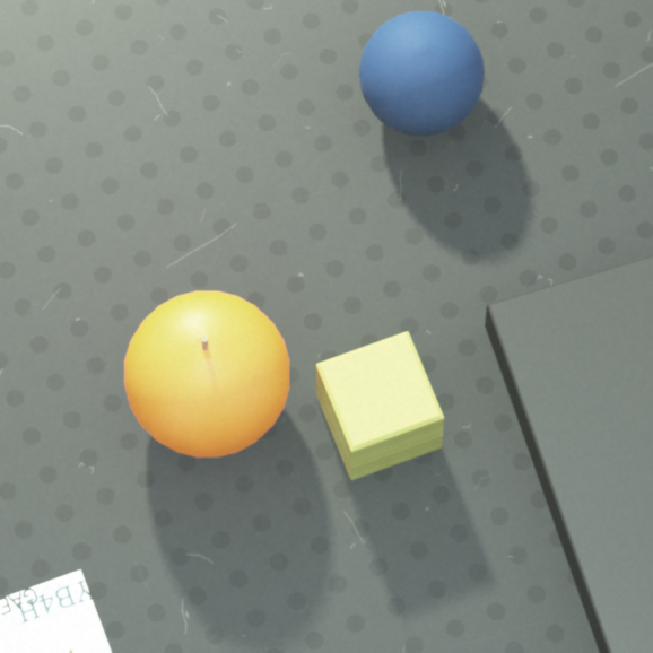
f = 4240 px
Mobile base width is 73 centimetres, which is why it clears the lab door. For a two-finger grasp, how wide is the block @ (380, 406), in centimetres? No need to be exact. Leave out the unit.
4
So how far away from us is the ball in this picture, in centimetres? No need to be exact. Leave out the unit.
167
